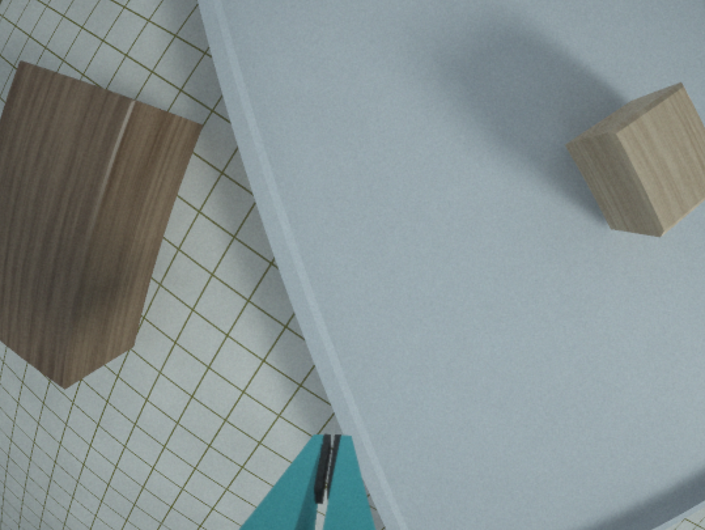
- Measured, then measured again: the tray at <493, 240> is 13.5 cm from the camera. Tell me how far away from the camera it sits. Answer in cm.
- 13.5 cm
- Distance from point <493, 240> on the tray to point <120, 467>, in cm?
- 18.9 cm
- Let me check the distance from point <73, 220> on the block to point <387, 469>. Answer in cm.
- 13.6 cm
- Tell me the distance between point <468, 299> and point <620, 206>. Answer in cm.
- 5.8 cm
